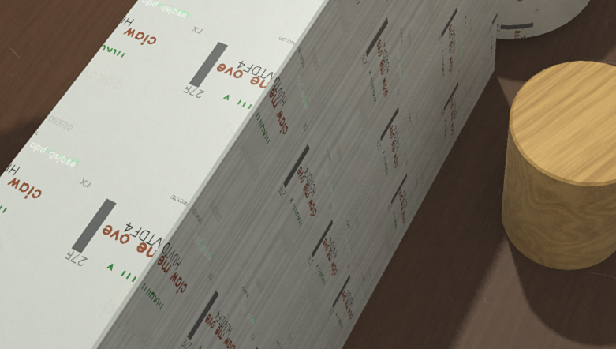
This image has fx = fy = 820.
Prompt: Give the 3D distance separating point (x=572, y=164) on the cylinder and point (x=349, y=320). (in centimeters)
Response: 11.6

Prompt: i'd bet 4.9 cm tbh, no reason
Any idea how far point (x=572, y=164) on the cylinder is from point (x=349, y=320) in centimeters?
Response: 11.6

